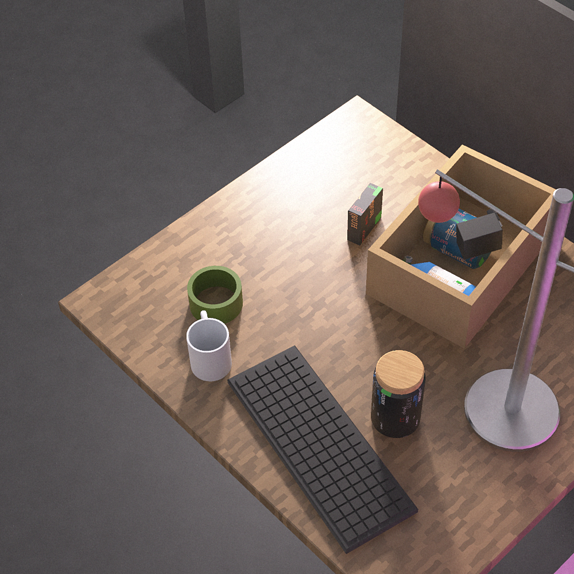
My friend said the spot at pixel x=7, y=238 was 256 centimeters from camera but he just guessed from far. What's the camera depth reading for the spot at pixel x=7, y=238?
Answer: 320 centimeters
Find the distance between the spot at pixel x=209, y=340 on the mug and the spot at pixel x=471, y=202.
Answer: 57 centimeters
